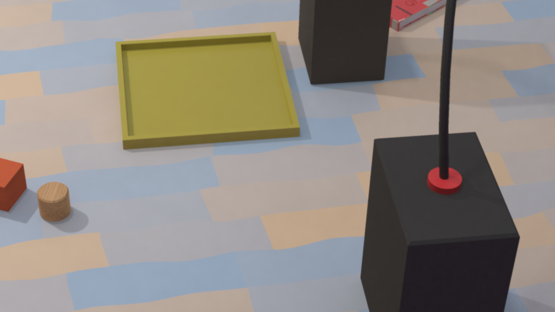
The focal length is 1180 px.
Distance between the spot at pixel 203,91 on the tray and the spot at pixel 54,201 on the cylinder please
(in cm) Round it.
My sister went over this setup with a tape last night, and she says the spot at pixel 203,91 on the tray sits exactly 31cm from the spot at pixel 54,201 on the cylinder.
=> The answer is 31cm.
